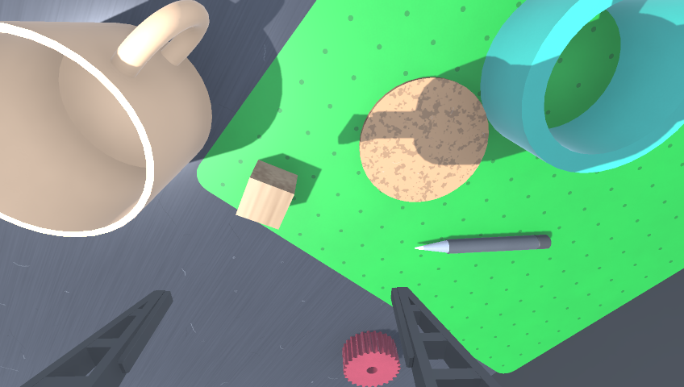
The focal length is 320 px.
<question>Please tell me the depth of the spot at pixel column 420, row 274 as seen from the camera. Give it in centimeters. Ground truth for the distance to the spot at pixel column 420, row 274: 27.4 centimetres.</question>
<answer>27.4</answer>
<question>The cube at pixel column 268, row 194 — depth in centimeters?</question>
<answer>19.8</answer>
